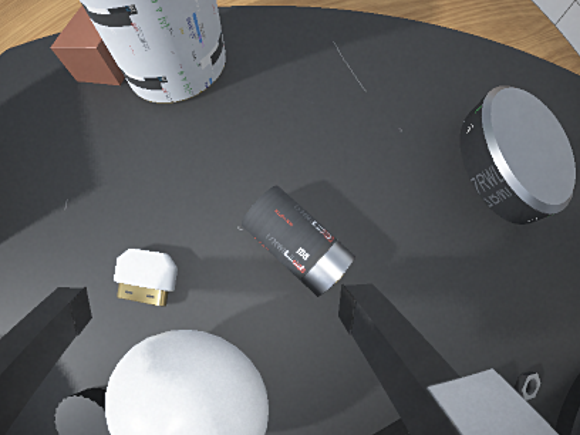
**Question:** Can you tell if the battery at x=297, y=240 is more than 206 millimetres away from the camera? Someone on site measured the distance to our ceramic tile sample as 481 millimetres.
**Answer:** No

